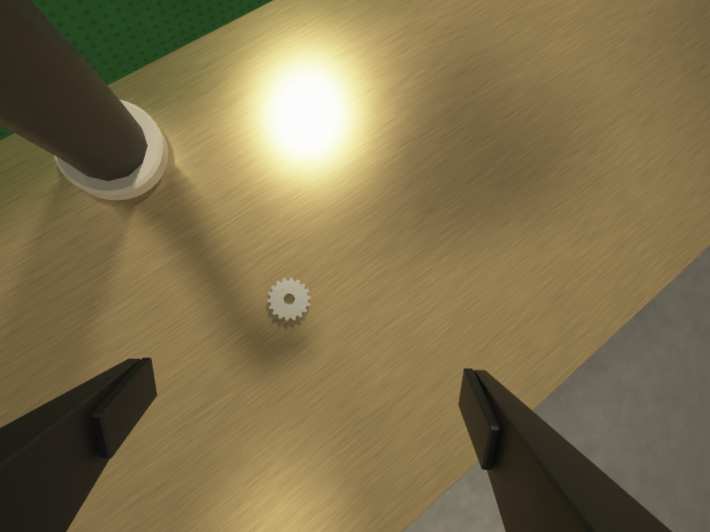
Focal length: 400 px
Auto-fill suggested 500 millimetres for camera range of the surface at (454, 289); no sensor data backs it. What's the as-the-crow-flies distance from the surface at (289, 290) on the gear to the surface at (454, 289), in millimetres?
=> 172
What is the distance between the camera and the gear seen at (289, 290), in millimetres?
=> 375
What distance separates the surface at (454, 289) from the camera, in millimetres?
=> 419
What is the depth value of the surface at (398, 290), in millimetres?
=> 408
